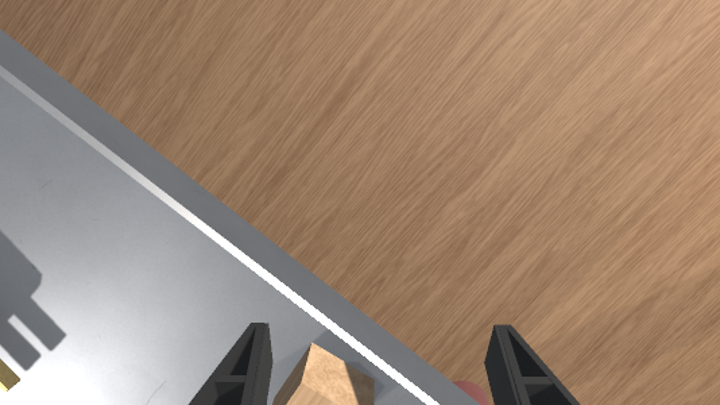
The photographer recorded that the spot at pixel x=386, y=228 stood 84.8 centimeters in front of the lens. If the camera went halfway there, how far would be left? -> That comes to 42.4 centimeters.
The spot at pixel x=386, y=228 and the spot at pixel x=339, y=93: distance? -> 22.6 centimeters
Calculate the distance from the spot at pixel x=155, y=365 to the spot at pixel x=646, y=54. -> It comes to 82.1 centimeters.
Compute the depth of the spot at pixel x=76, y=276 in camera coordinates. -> It's 17.7 centimeters away.
